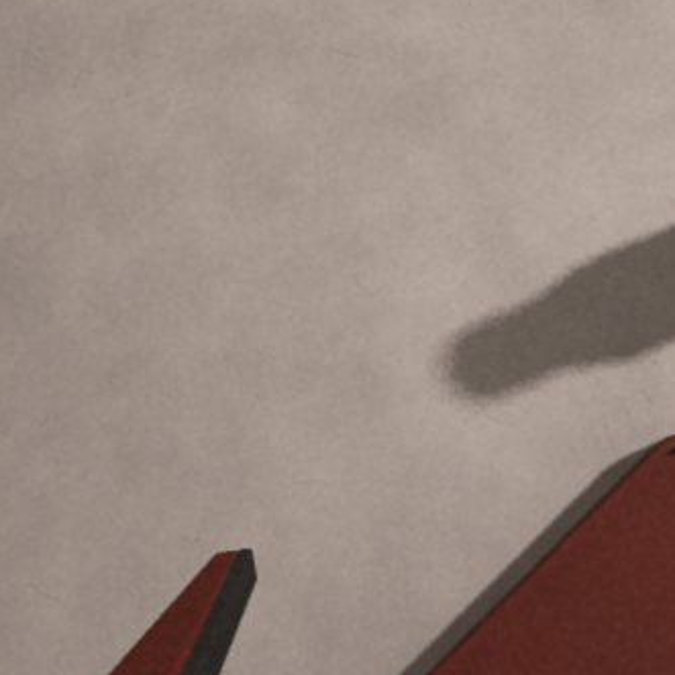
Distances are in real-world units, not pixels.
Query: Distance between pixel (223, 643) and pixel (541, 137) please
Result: ~0.233 meters
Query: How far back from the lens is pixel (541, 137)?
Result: ~0.235 meters
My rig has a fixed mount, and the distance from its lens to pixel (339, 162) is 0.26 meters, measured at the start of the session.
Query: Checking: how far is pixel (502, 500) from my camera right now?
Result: ~0.197 meters
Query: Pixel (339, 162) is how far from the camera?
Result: 0.26 meters
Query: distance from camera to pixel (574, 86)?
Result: ~0.236 meters
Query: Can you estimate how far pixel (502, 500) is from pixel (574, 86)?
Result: ~0.19 meters
